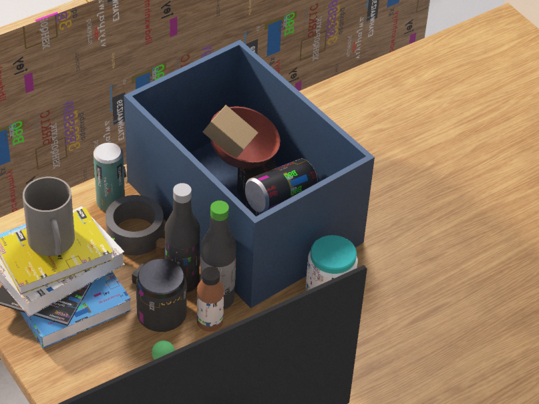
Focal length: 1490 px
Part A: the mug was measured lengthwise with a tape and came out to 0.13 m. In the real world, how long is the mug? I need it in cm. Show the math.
Actual size ≈ 13.0 cm (as stated)
Answer: 13.0 cm
